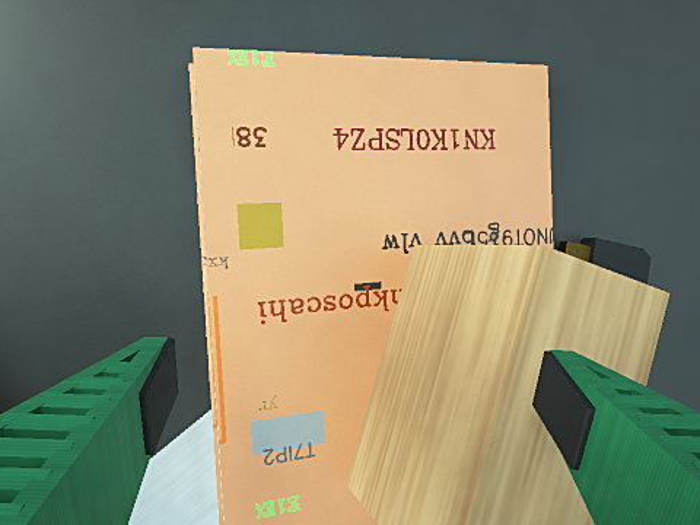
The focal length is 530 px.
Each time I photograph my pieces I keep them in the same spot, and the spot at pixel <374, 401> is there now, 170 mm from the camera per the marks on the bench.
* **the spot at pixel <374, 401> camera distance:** 170 mm
